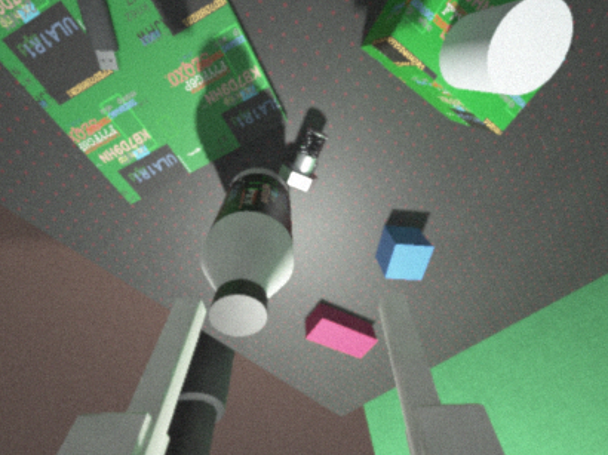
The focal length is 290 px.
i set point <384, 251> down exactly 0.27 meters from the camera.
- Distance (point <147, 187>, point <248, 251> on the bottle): 0.14 meters
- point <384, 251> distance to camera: 0.27 meters
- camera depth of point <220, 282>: 0.15 meters
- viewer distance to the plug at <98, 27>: 0.18 meters
